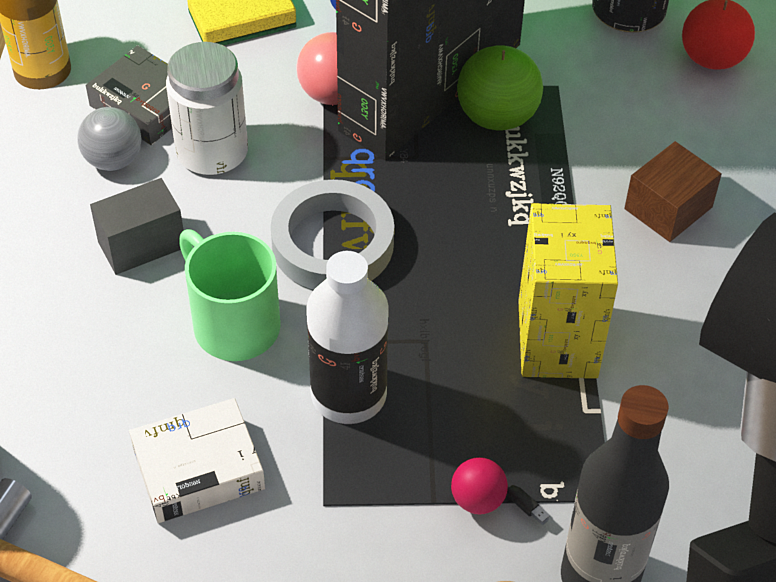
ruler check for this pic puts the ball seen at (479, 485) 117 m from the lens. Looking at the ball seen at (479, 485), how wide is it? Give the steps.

117 m can't be right, so I'll go by the picture.
Distance ≈ 116.6 cm
Opposite edges: (451, 486), (507, 486)
Span in the image = 507 - 451 = 56 px
Focal length ≈ 1550 px
True span = distance × span in the image / focal length = 116.6 × 56 / 1550 = 4.2 cm
